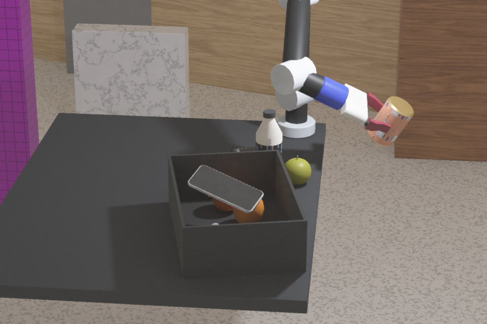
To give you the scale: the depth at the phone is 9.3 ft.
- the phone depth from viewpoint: 9.3 ft
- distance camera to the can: 10.2 ft
